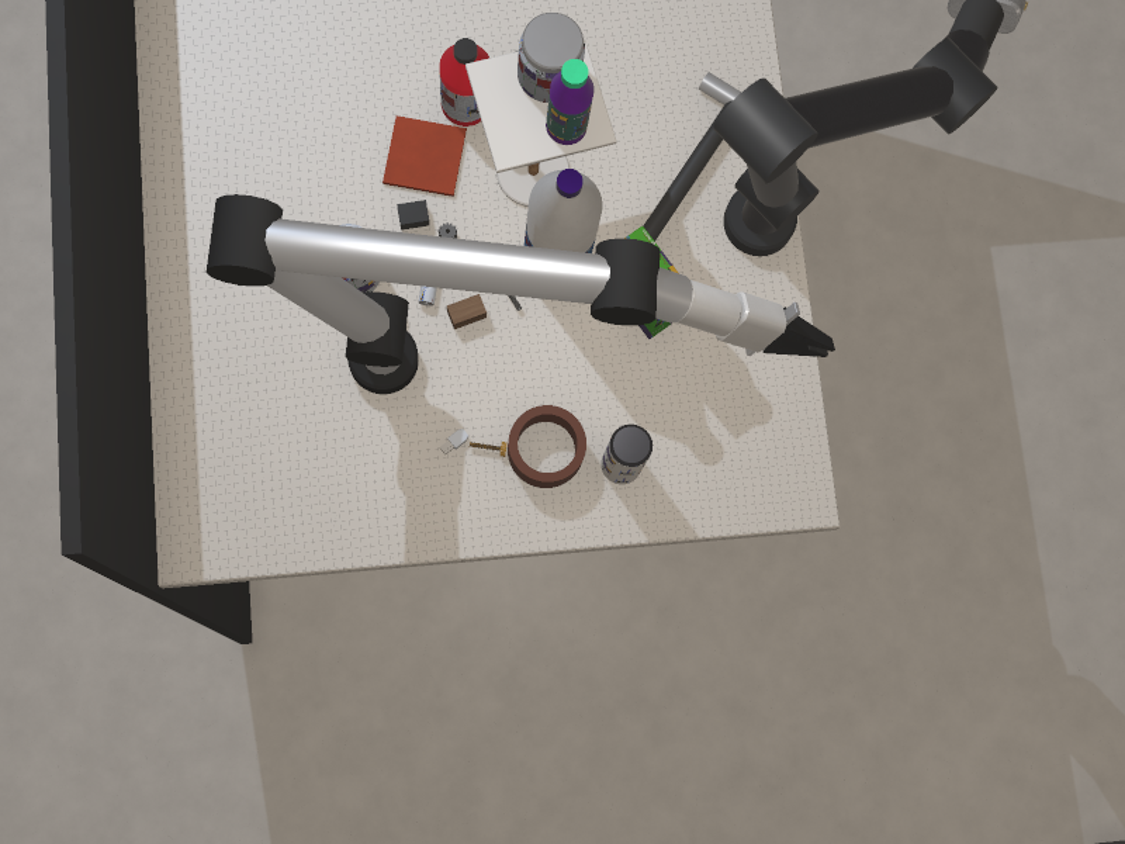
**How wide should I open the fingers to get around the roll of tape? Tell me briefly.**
Probably around 10 cm.

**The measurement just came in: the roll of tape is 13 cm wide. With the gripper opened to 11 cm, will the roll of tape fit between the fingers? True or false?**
false

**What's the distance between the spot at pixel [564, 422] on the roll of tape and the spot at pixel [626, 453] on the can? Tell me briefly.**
18 cm

